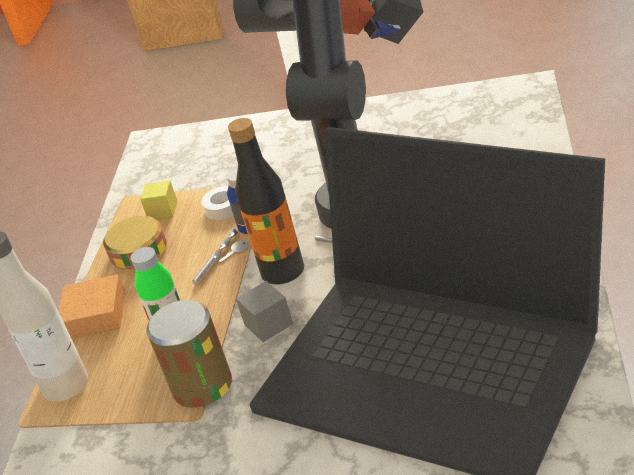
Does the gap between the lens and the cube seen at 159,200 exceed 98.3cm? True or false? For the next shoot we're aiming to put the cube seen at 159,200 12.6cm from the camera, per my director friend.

true

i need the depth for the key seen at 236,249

145cm

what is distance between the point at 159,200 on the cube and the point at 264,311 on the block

33.9cm

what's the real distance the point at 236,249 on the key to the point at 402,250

28cm

